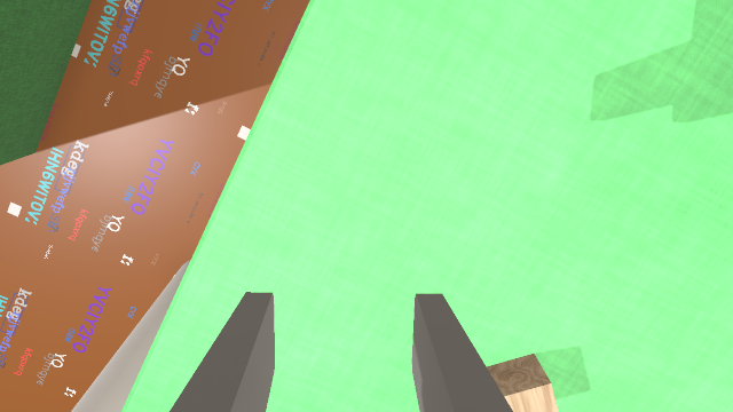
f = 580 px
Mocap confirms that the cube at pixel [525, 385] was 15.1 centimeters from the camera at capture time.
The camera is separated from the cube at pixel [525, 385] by 15.1 centimeters.
